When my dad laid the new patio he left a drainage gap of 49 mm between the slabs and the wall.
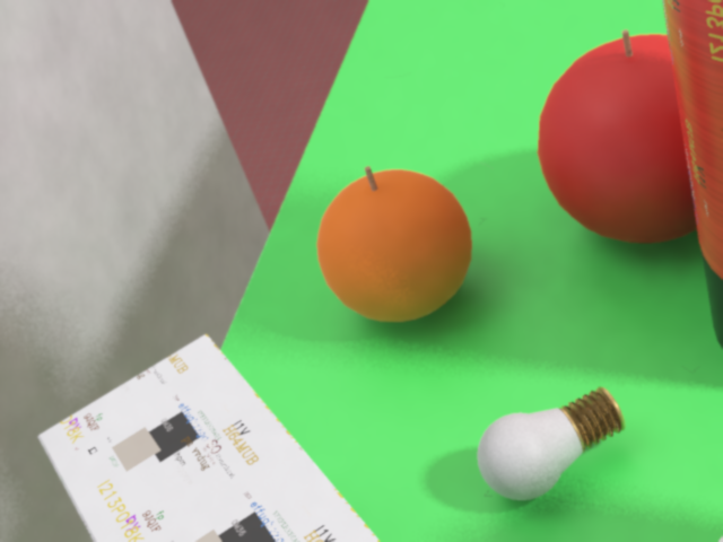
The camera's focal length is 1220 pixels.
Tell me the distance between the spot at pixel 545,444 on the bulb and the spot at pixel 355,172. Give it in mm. 232
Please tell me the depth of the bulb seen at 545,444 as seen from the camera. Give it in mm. 390
